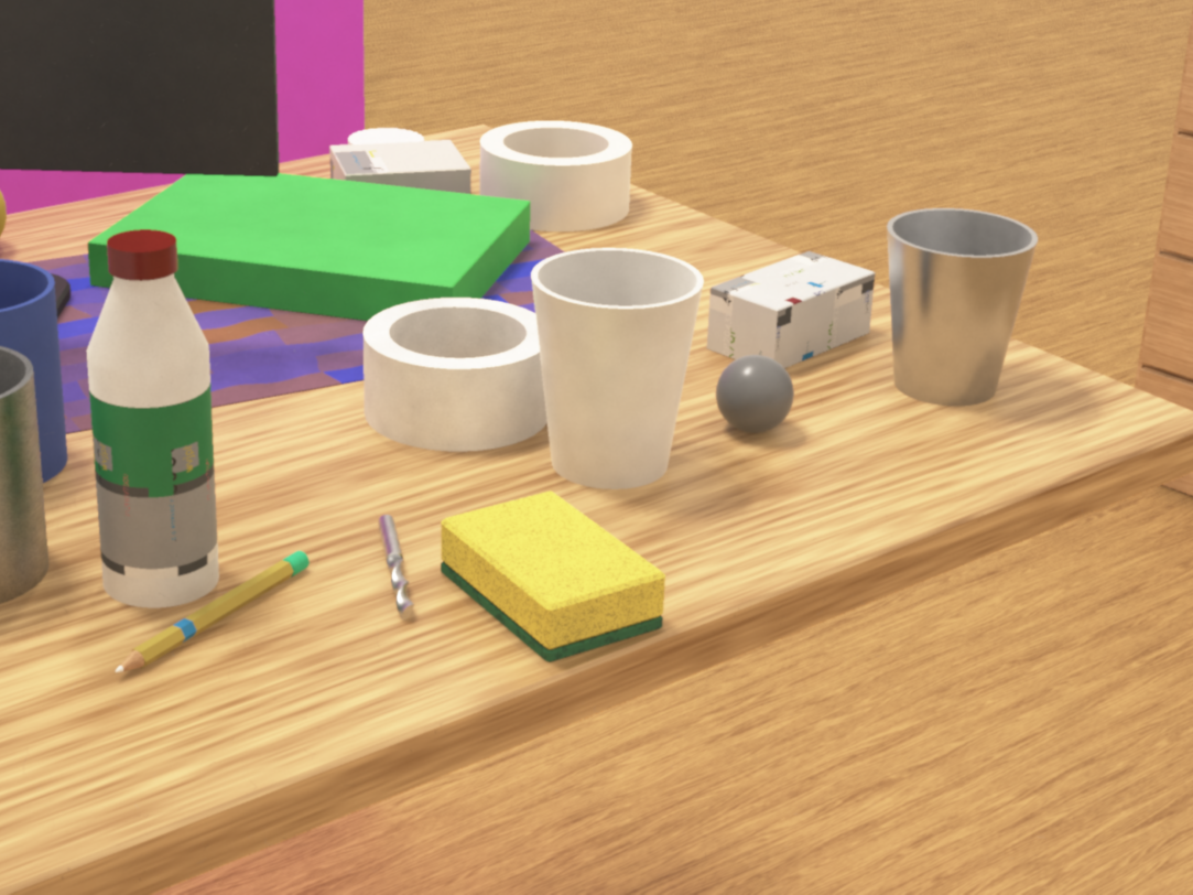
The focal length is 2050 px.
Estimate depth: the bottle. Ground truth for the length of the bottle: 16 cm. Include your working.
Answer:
Real size = 16.0 cm (given)
Endpoints: (141, 229), (161, 607)
Size in the image = √((161 - 141)² + (607 - 229)²) = 379 px
Depth = focal length × real size / size in the image = 2050 × 16.0 / 379 = 86.5 cm
